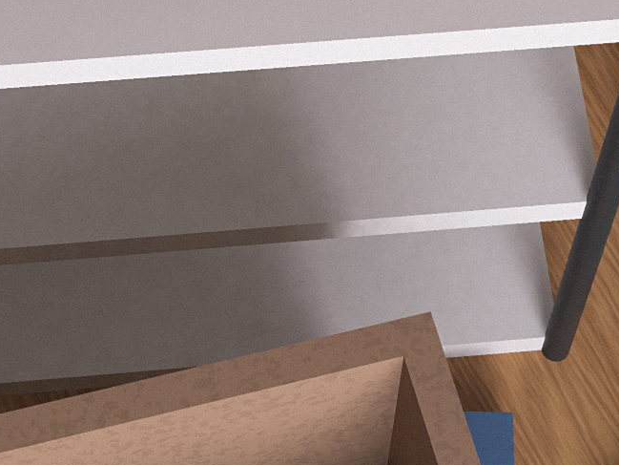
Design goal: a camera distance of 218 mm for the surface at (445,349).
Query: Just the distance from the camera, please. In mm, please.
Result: 894
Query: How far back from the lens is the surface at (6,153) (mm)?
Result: 781
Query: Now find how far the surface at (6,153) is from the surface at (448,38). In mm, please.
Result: 213
